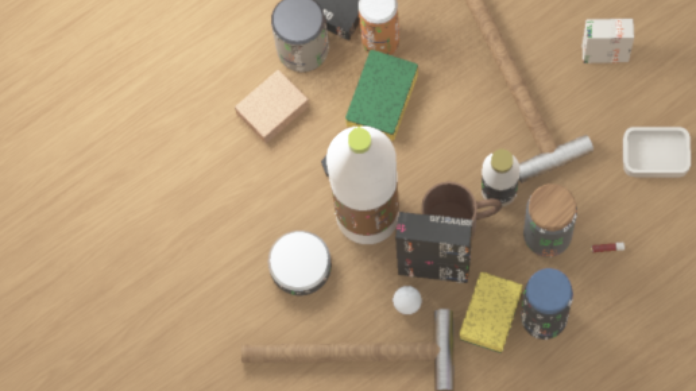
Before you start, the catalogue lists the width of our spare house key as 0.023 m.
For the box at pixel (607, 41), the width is 0.07 m.
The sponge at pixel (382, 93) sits 2.87 m from the camera.
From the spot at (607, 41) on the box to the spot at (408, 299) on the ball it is 0.45 m.
